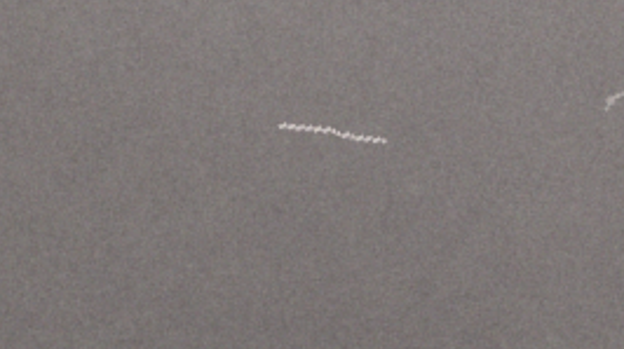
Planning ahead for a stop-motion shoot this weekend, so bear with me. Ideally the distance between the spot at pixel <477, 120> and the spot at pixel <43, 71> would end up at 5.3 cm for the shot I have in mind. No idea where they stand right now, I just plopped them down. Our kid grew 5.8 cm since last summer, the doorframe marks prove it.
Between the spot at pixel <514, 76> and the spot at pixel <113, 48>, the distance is 5.4 cm.
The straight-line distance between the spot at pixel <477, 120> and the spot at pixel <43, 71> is 5.9 cm.
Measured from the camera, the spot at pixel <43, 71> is 10.9 cm away.
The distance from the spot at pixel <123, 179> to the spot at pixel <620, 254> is 7 cm.
